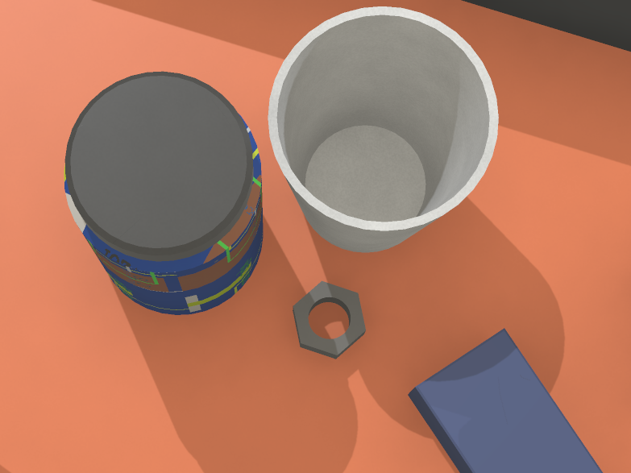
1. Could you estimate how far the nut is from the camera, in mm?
624 mm
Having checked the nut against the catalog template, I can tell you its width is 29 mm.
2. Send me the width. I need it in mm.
29 mm
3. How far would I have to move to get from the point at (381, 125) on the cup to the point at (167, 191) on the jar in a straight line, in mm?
152 mm
